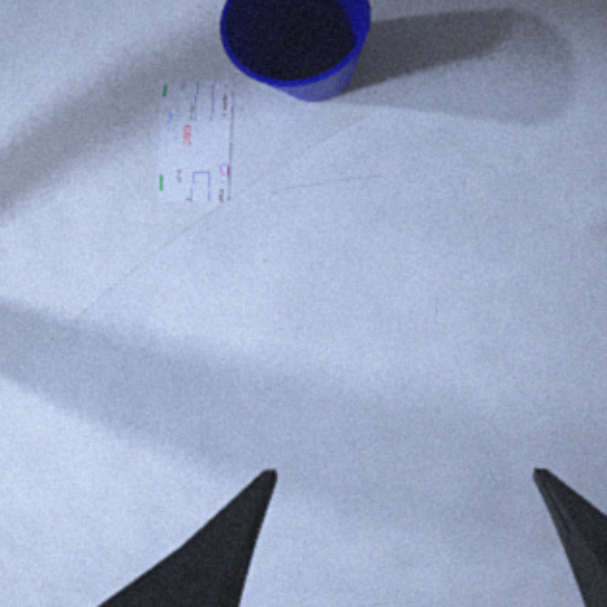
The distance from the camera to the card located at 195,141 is 31 cm.
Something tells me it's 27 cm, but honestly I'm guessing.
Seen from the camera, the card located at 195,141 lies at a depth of 31 cm.
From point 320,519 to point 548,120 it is 36 cm.
